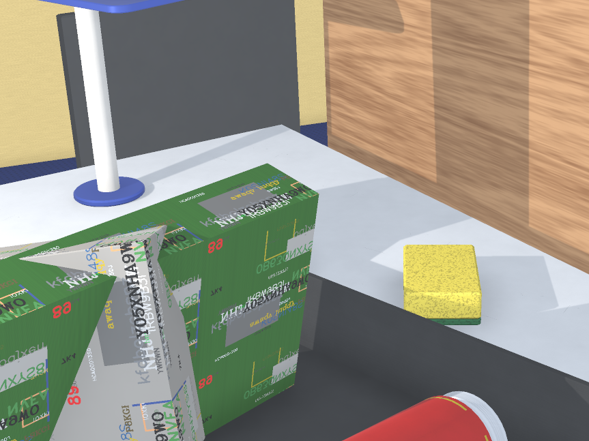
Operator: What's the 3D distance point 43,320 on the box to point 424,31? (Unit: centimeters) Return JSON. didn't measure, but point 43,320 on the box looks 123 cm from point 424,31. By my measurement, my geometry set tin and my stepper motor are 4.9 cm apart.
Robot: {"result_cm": 80.4}
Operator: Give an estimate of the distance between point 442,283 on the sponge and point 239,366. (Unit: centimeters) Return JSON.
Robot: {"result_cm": 24.1}
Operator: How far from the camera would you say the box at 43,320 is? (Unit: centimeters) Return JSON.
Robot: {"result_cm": 61.1}
